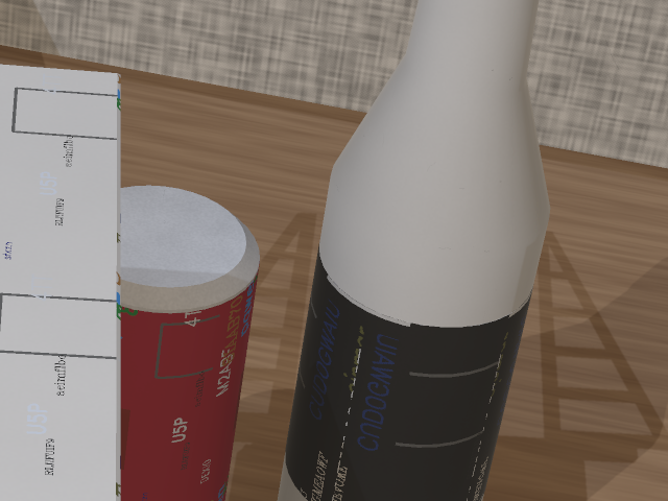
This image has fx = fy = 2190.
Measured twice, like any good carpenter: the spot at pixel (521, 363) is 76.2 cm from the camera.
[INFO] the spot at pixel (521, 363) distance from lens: 76.2 cm
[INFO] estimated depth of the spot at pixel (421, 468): 60.8 cm
